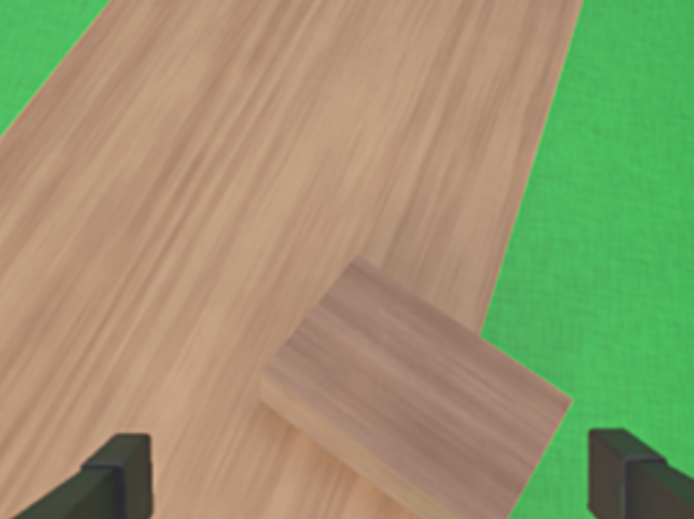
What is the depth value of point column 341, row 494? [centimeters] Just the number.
27.3
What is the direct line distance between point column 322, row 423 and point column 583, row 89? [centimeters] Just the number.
25.4
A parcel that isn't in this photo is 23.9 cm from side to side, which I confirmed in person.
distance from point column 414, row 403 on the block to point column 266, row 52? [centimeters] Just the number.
21.8
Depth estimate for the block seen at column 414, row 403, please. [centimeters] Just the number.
25.5
